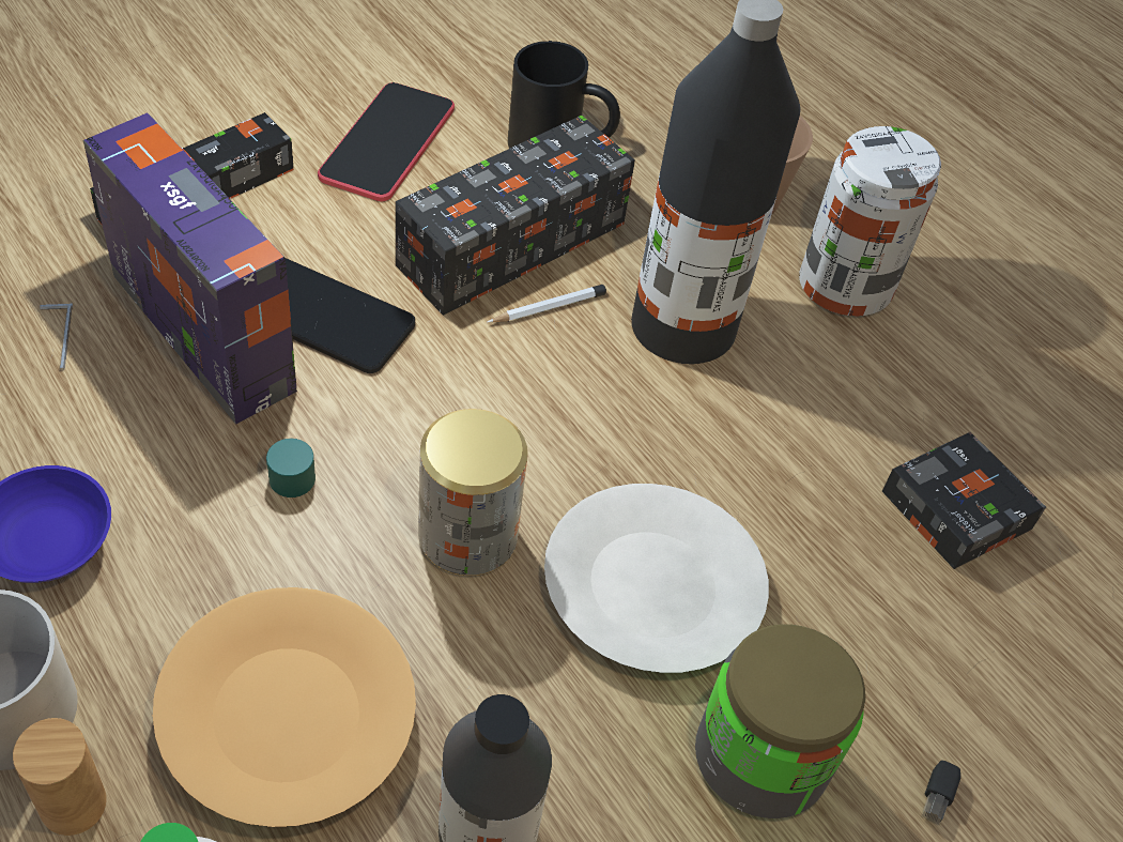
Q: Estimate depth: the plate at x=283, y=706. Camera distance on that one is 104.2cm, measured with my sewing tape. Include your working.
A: Distance from the camera ≈ 104.2 cm, as given
There's nothing to calculate: the depth is 104.2 cm.
